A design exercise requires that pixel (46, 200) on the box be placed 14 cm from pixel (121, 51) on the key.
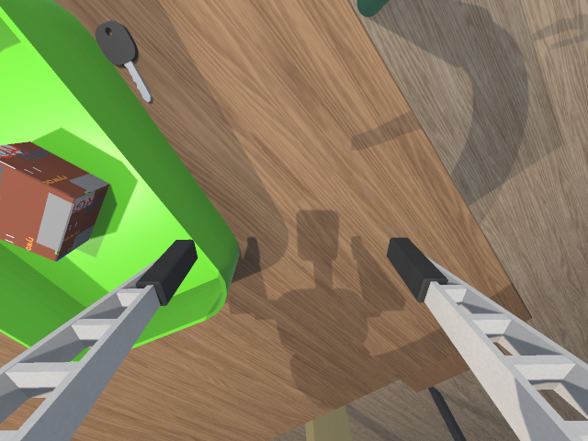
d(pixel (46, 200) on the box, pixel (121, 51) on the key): 10.9 cm
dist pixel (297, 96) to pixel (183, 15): 8.2 cm
